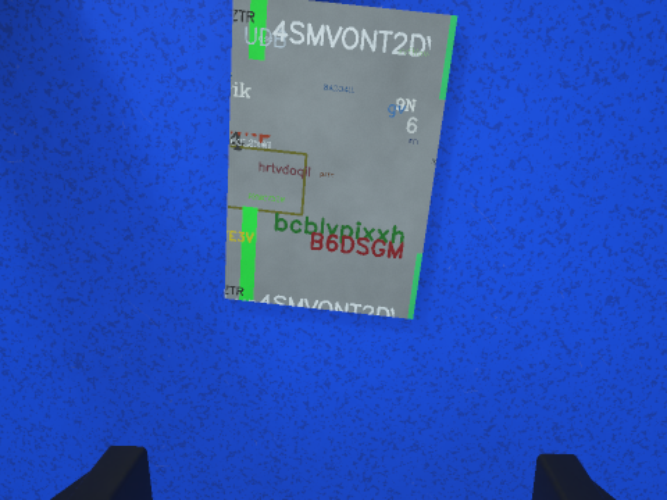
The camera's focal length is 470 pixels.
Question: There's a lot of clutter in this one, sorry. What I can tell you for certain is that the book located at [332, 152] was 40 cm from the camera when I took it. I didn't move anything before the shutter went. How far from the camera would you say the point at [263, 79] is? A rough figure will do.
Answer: 39 cm

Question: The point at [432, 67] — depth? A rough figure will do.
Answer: 38 cm

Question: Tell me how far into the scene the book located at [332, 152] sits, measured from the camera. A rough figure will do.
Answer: 40 cm

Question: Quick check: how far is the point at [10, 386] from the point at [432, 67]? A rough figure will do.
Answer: 53 cm

